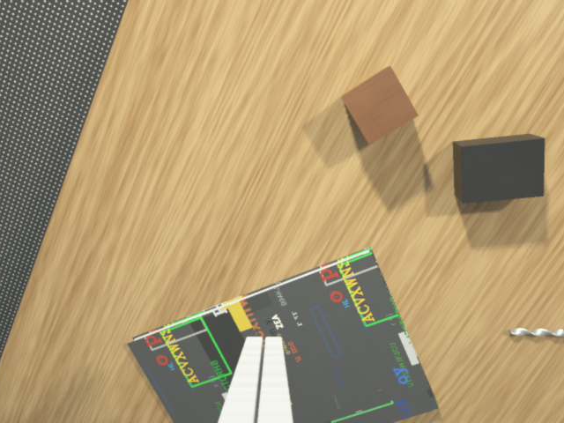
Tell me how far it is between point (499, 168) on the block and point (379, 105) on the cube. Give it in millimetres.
approx 83mm

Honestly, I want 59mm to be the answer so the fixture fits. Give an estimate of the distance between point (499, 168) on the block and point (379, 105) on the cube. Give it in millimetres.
Around 83mm.

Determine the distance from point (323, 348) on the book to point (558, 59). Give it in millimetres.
About 245mm, straight-line.

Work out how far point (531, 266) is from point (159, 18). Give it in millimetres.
Around 296mm, point to point.

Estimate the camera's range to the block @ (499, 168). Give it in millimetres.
It's 271mm away.

